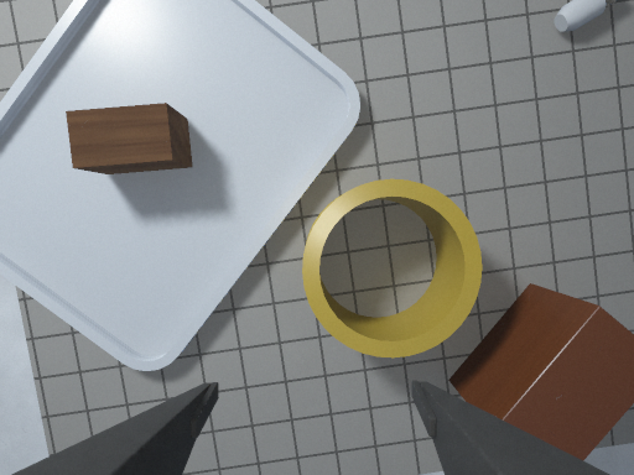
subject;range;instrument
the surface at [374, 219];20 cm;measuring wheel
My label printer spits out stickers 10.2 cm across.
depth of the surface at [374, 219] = 20 cm
